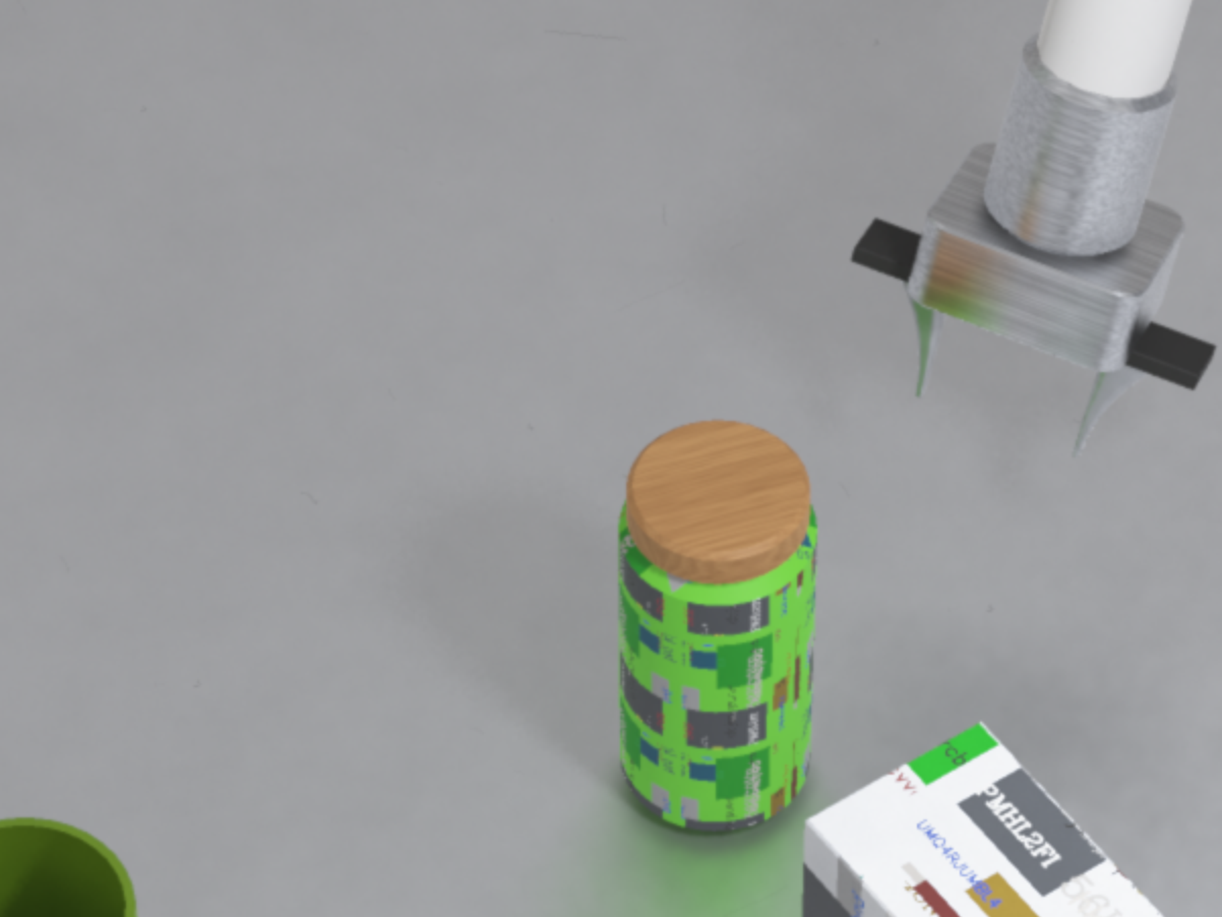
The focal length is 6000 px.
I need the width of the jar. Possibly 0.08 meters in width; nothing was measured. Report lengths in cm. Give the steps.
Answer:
Depth: about 182.7 cm
Endpoints: (619, 626), (812, 626)
Apparent span = 812 - 619 = 193 px
Real span = depth * apparent span / focal length = 182.7 * 193 / 6000 = 5.9 cm
